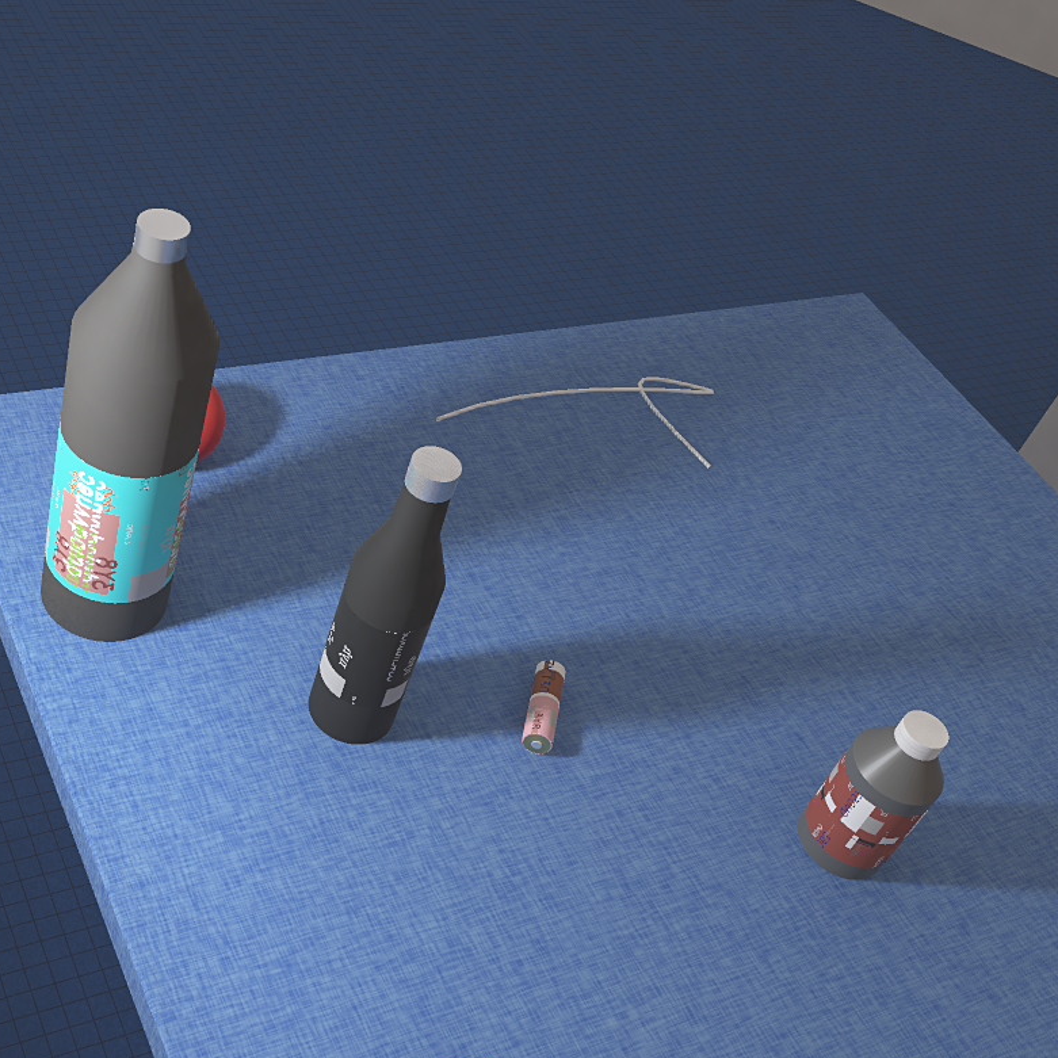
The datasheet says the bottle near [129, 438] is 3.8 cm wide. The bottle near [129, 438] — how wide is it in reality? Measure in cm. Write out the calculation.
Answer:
True size ≈ 3.8 cm (your figure)
So the width is 3.8 cm.
